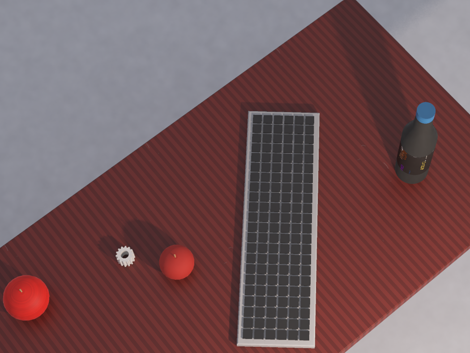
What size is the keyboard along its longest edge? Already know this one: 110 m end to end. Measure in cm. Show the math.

110 m can't be right, so I'll go by the picture.
Depth: about 189.7 cm
Edges: (275, 346), (281, 112)
Span in the image = sqrt((281 - 275)^2 + (346 - 112)^2) = 234 px
Focal length: about 1090 px
Actual span = depth * span in the image / focal length = 189.7 * 234 / 1090 = 40.7 cm
